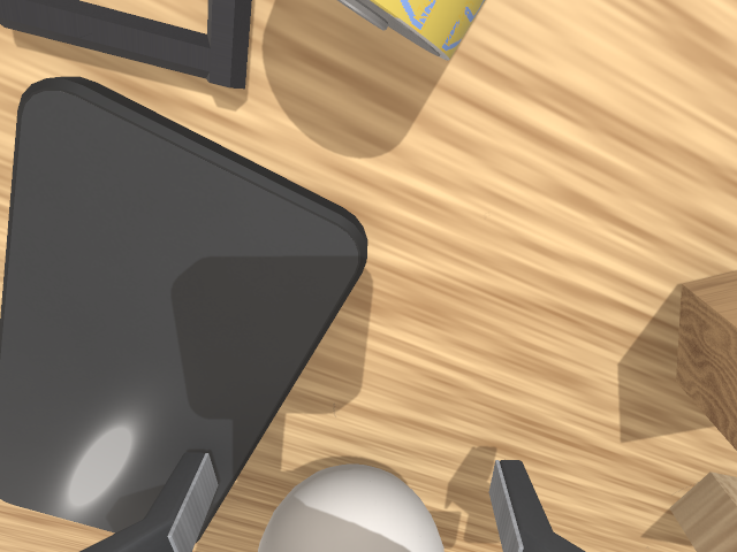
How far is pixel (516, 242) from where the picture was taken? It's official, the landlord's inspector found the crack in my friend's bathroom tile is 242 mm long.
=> ~98 mm
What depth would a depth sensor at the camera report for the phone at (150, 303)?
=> ~99 mm
